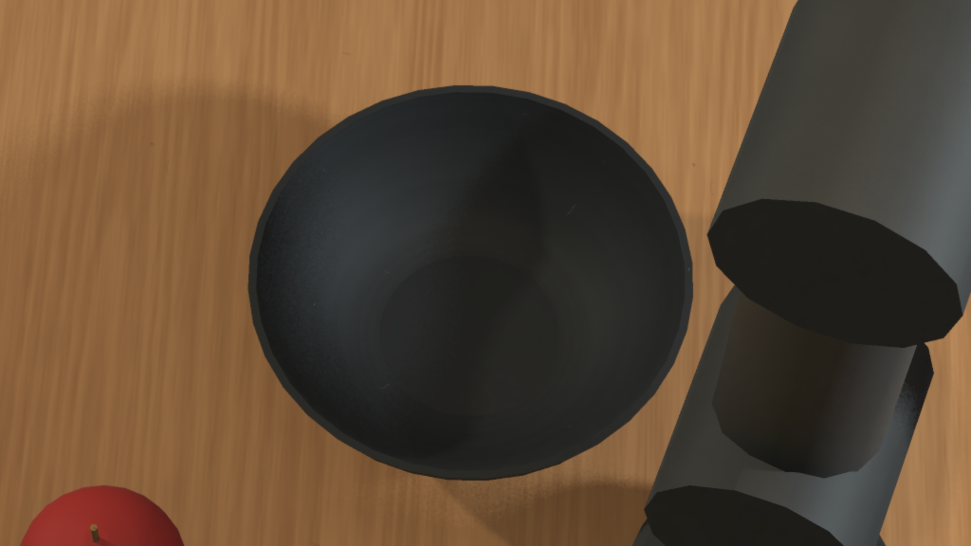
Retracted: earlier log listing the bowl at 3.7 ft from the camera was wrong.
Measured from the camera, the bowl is 4.6 ft away.
